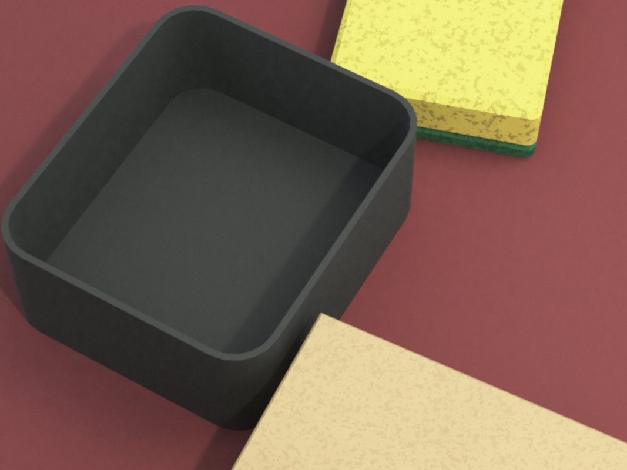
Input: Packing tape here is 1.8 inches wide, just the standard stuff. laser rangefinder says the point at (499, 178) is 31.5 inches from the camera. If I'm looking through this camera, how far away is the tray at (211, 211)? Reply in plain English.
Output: The distance between the lens and the tray at (211, 211) is 30.9 inches.
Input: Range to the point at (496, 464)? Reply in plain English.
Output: The z-distance from the camera to the point at (496, 464) is 26.2 inches.
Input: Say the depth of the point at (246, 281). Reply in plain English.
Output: Relative to the camera, the point at (246, 281) sits at a depth of 30.2 inches.
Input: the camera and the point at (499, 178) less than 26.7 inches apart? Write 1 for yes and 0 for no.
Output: 0
